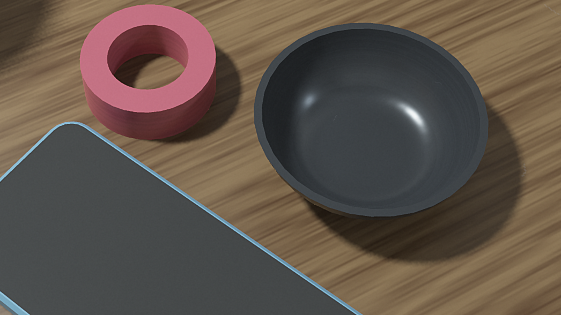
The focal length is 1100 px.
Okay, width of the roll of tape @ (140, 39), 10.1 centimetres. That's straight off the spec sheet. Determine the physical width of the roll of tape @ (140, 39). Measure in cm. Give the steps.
Real size = 10.1 cm (given)
No estimate is needed, so the answer is 10.1 cm.
